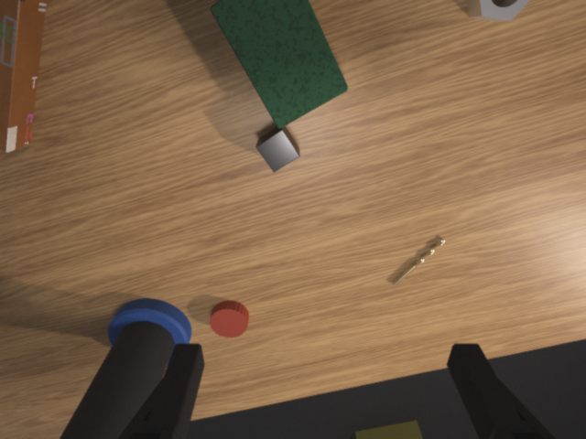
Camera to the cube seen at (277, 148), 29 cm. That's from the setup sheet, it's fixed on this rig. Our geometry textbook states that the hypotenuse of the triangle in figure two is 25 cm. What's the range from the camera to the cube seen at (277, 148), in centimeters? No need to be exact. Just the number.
29
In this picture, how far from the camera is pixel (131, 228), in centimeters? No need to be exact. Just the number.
35
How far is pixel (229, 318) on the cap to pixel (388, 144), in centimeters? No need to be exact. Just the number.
25
